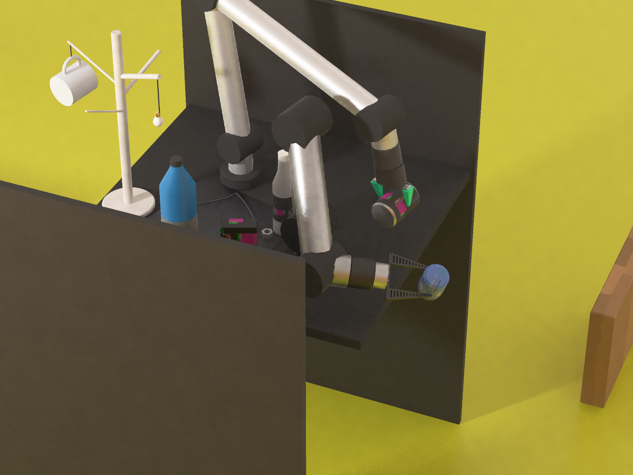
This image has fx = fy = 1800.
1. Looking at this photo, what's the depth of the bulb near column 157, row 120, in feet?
14.5
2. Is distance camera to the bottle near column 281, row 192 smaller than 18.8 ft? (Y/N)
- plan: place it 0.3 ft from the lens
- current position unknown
Y
